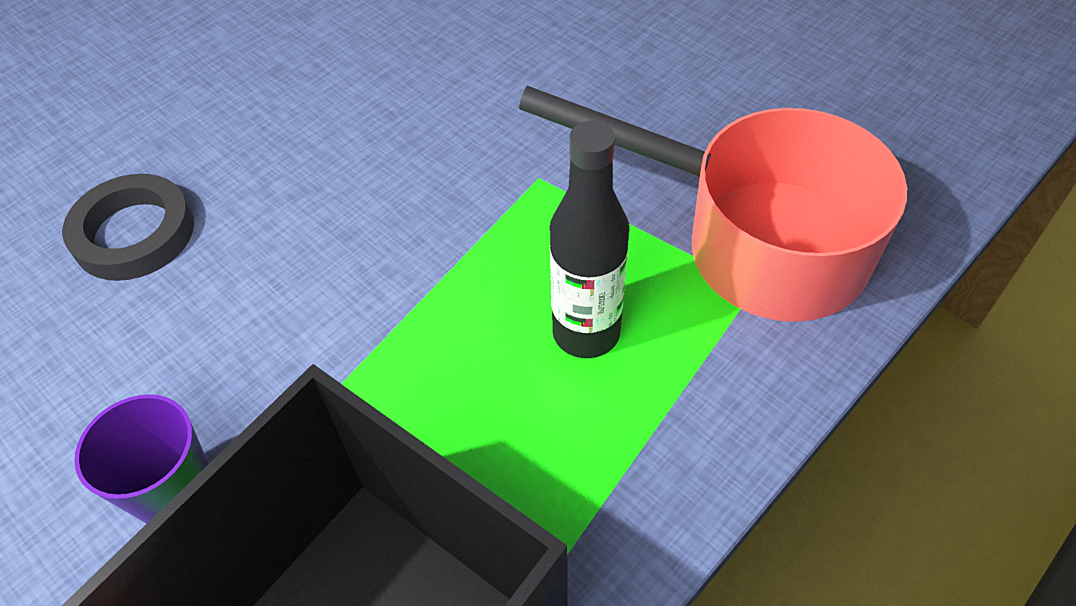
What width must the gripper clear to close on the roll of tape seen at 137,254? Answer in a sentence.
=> The roll of tape seen at 137,254 has a width of 4.4 in.
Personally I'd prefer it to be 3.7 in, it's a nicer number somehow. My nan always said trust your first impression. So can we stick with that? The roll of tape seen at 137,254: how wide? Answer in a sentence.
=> For the roll of tape seen at 137,254, the width is 4.4 in.
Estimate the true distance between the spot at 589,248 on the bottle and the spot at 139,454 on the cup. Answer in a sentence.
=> The direct distance between the spot at 589,248 on the bottle and the spot at 139,454 on the cup works out to 14.7 in.
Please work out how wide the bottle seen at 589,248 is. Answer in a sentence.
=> The bottle seen at 589,248 measures 2.2 in across.
